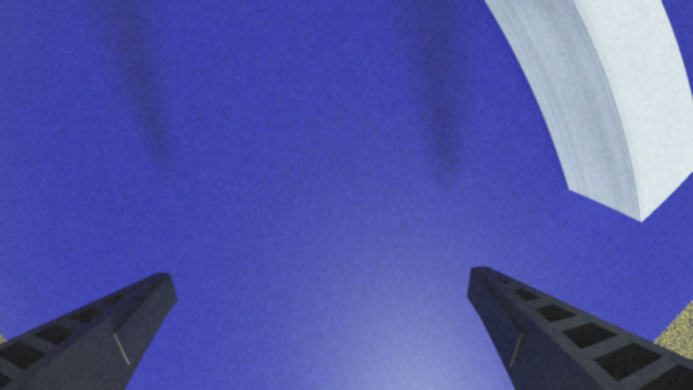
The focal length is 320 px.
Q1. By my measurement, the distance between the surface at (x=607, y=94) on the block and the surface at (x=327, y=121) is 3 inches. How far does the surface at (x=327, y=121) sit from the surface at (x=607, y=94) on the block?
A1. 3 inches

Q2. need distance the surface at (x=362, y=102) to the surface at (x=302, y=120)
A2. Roughly 0.7 inches

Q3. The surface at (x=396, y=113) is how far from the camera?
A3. Roughly 3.6 inches

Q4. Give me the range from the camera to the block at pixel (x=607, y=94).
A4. Roughly 2 inches

